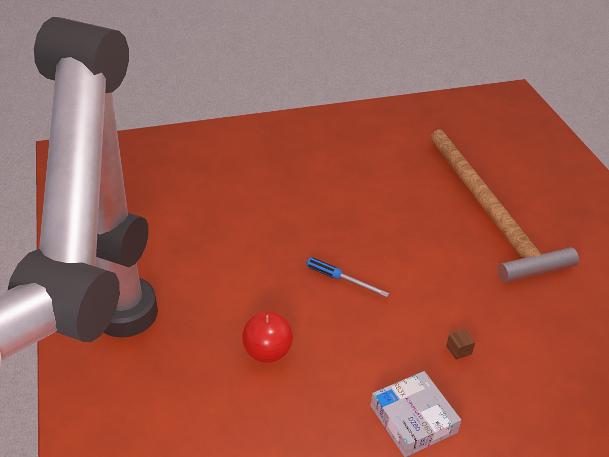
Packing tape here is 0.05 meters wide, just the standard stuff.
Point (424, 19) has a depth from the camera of 3.52 meters.
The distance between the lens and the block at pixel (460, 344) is 0.89 meters.
